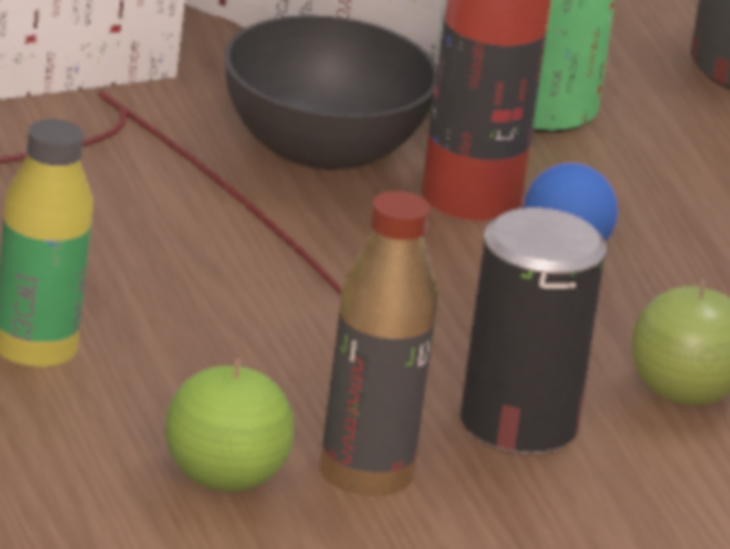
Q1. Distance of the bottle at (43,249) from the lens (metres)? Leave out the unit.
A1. 3.5

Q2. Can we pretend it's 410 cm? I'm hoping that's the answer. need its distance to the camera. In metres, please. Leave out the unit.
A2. 3.5

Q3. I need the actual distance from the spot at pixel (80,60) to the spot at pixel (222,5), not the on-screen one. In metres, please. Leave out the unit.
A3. 0.14

